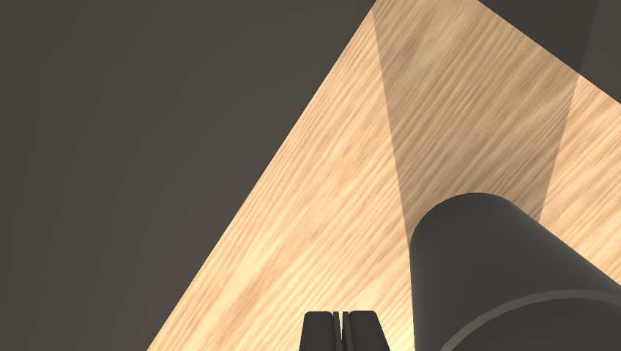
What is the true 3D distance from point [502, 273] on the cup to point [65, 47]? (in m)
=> 0.185
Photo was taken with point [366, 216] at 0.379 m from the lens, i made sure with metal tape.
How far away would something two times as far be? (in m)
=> 0.758
